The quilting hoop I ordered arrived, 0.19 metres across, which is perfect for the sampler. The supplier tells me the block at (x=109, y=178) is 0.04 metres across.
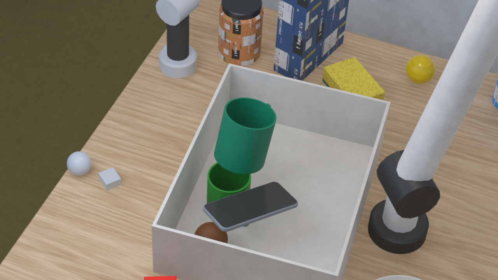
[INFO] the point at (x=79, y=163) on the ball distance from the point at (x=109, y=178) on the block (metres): 0.07
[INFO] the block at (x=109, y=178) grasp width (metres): 0.04
